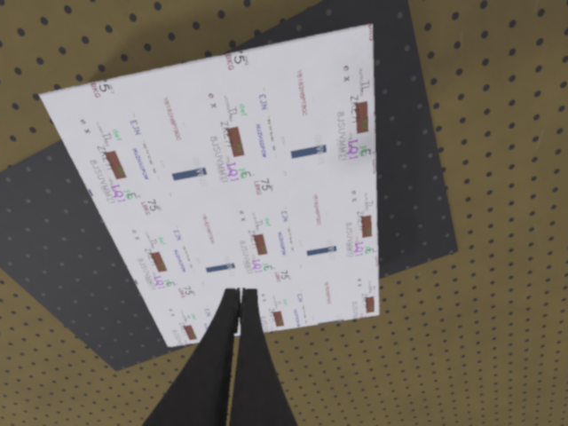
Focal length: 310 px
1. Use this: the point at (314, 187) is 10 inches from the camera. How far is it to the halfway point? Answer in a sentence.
That would be 5 inches.
